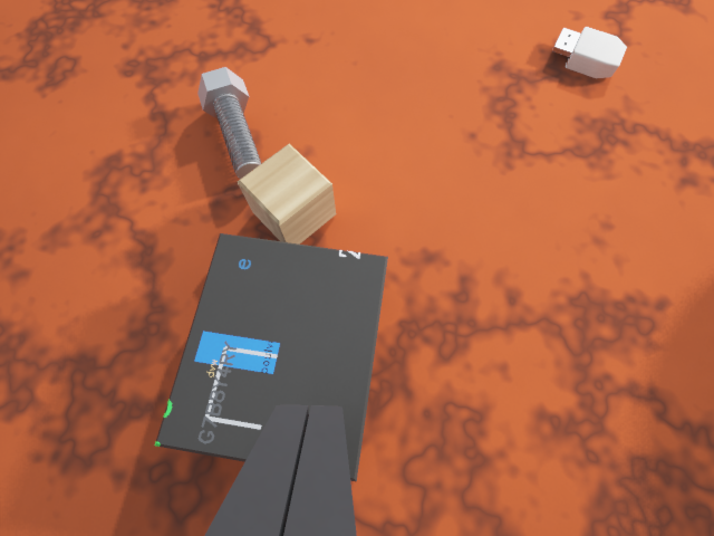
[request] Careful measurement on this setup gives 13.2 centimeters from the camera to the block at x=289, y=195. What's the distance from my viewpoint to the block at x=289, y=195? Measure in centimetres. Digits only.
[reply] 13.2
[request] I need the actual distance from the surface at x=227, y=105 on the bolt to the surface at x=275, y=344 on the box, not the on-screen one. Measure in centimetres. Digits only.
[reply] 10
